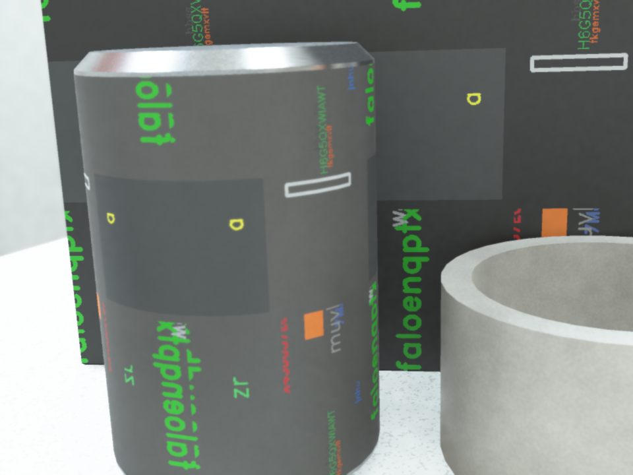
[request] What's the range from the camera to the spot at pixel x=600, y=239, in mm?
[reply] 249 mm from the camera.
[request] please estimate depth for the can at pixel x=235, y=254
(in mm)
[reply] Around 177 mm.
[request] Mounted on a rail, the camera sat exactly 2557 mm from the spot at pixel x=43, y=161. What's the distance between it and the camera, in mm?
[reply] It's 2557 mm away.
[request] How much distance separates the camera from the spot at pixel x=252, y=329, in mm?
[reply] 180 mm from the camera.
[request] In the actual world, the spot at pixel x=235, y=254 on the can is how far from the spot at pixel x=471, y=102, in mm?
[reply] 106 mm
